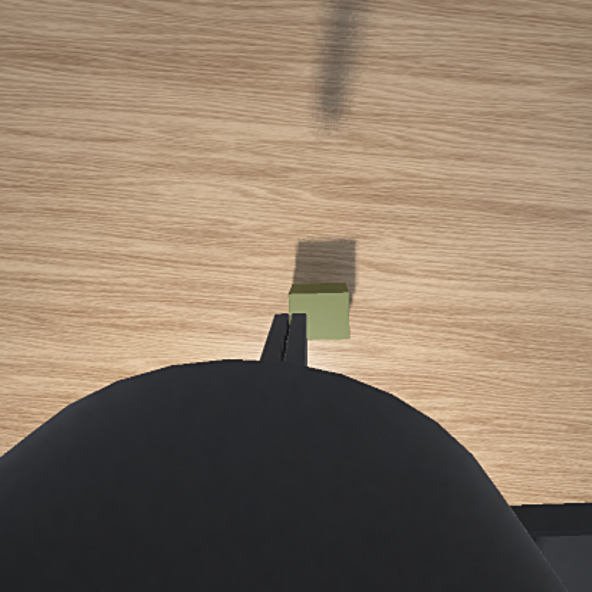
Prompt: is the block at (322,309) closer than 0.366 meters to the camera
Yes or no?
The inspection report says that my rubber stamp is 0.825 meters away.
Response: yes

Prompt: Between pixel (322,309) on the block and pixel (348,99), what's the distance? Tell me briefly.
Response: 0.159 meters

